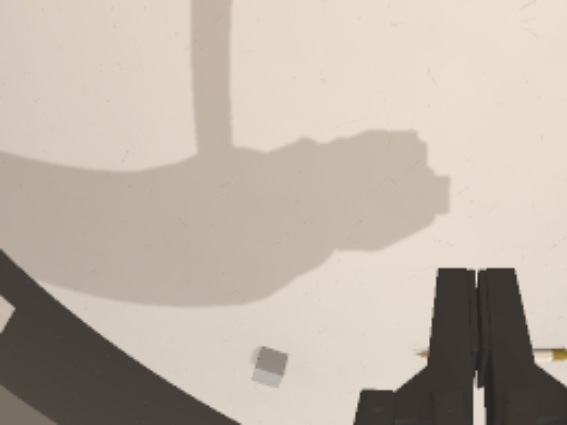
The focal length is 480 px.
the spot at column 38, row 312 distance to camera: 207 centimetres
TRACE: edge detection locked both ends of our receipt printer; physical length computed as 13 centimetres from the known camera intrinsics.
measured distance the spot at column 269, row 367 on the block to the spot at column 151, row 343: 12.4 centimetres
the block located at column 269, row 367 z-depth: 35.2 centimetres
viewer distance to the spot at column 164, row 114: 23.3 centimetres
